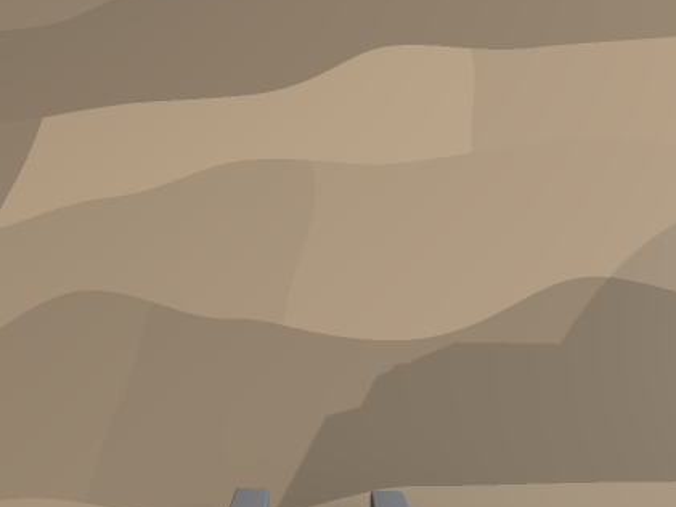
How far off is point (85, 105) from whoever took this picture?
Roughly 9.9 in.
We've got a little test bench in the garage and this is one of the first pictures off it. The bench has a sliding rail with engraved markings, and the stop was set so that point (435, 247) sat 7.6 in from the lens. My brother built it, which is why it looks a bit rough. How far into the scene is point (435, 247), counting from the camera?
7.6 in.
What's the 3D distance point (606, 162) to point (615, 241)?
Roughly 1.3 in.
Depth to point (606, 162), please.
Roughly 8 in.
